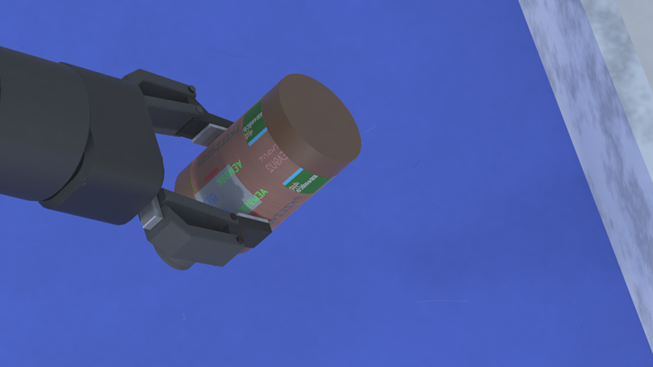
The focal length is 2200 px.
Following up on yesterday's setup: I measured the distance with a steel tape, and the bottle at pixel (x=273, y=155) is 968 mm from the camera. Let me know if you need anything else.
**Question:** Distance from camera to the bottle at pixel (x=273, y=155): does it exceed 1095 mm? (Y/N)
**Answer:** N

